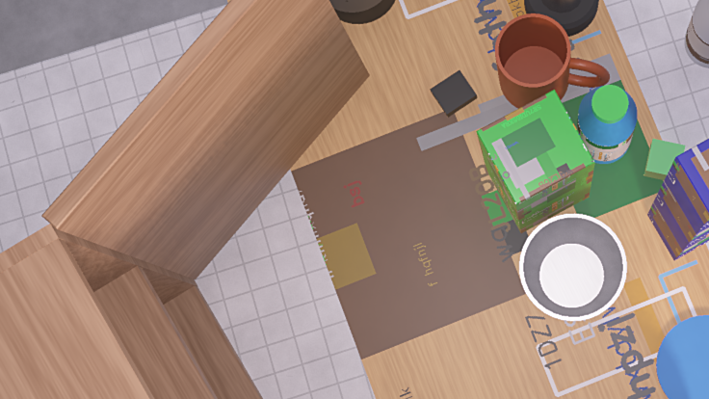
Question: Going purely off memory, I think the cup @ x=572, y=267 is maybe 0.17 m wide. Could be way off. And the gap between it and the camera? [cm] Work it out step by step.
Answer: True size ≈ 9.3 cm
Opposite edges: (519, 267), (626, 267)
Size in pixels = 626 - 519 = 107 px
Focal length ≈ 1400 px
Distance from the camera = focal length × true size / size in pixels = 1400 × 9.3 / 107 = 121.7 cm
